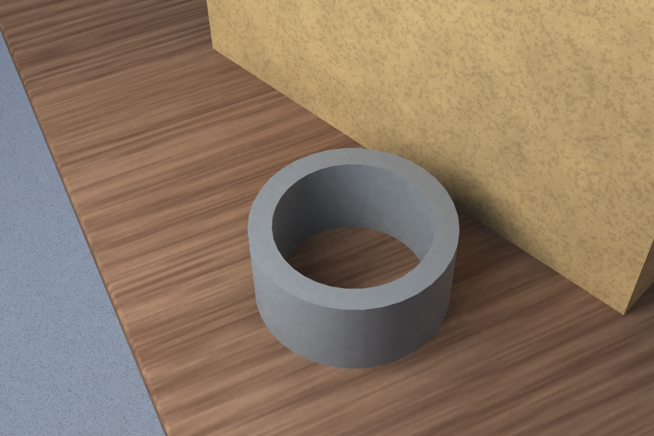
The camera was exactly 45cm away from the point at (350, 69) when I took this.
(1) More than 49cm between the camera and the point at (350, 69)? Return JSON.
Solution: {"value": false}
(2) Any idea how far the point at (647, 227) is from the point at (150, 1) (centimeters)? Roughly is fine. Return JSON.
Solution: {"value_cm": 33}
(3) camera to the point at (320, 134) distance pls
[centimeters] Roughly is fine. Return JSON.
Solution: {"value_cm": 49}
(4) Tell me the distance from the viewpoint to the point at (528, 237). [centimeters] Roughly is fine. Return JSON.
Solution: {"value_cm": 43}
